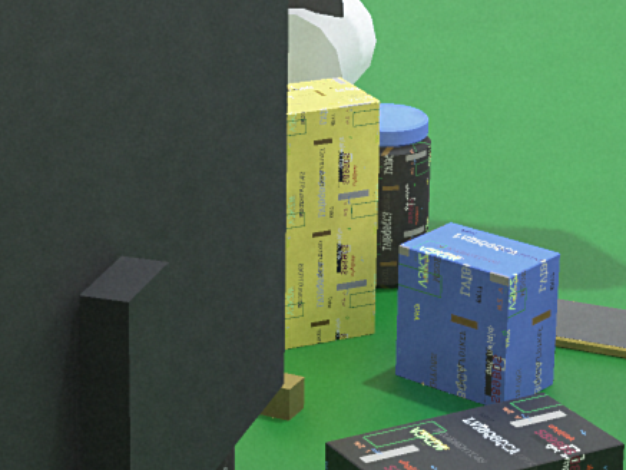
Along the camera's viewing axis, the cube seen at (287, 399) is 1722 millimeters out.
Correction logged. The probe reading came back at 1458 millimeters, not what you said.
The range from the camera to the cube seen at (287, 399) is 1458 millimeters.
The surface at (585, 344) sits 1561 millimeters from the camera.
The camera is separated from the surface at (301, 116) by 1510 millimeters.
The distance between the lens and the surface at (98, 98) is 1005 millimeters.
